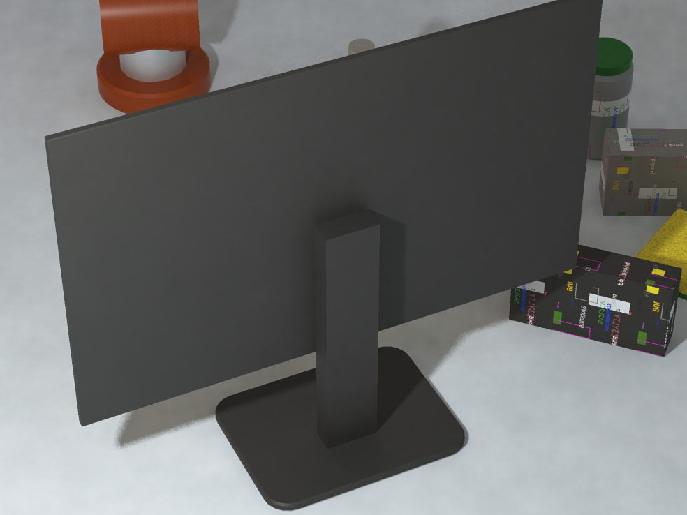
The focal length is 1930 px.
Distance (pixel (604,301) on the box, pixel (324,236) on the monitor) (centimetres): 40
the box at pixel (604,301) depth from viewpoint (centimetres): 204
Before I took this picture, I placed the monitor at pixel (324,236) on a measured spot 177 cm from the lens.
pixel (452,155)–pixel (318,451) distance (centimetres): 34
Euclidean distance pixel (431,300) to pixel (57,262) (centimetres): 49
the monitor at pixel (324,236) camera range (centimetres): 177
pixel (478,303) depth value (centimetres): 213
